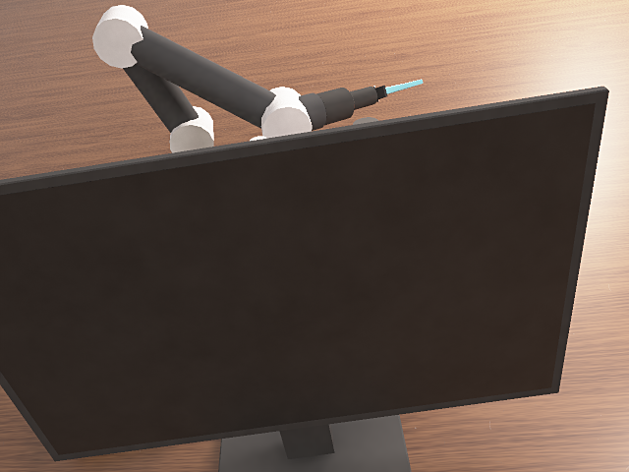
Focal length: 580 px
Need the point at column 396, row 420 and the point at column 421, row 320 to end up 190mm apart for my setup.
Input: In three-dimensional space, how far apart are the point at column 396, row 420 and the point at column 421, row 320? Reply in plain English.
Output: Close to 211mm.
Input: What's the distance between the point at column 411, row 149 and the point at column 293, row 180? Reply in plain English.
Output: Approximately 92mm.
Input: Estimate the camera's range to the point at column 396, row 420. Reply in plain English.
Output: The point at column 396, row 420 sits about 691mm away.
